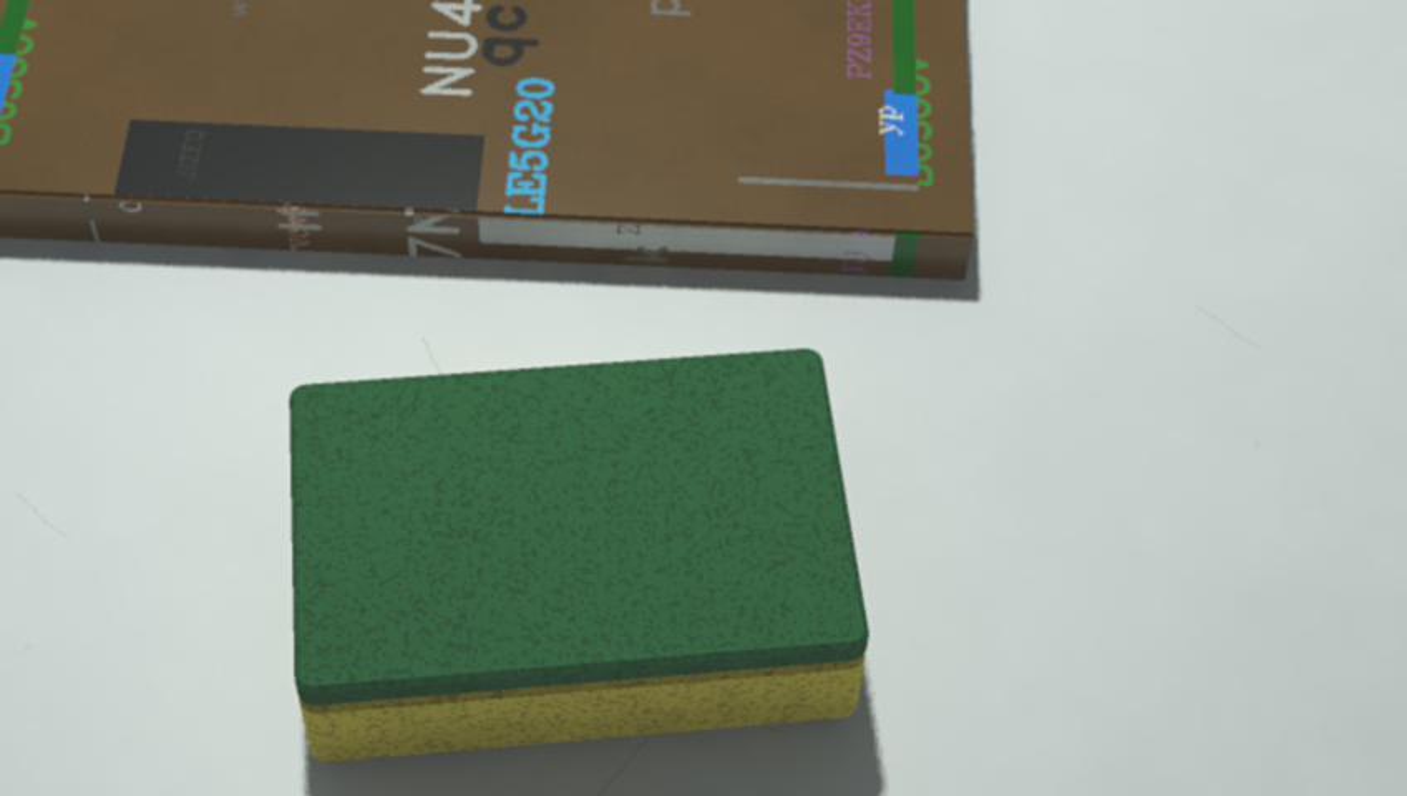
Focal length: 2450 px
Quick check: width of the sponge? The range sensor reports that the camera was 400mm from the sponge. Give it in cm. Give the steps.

Depth ≈ 40.0 cm (as stated)
Edge pixels: (559, 367), (587, 738)
Size in the image = √((587 - 559)² + (738 - 367)²) = 372 px
True size = depth · size in the image / focal length = 40.0 · 372 / 2450 = 6.1 cm
